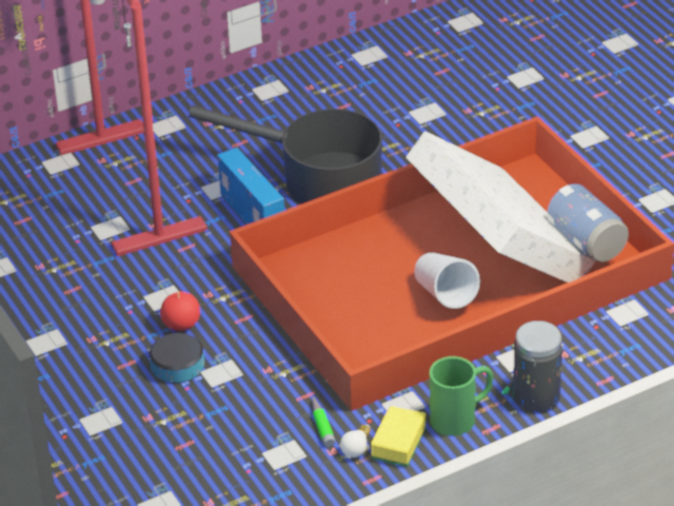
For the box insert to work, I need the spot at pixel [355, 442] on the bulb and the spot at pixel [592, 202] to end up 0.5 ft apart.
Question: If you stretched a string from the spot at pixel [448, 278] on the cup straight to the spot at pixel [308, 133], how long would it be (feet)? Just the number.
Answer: 1.4

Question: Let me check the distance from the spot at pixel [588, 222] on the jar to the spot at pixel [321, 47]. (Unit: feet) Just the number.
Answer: 2.7

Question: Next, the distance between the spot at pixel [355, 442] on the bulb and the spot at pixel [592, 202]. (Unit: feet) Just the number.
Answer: 1.9

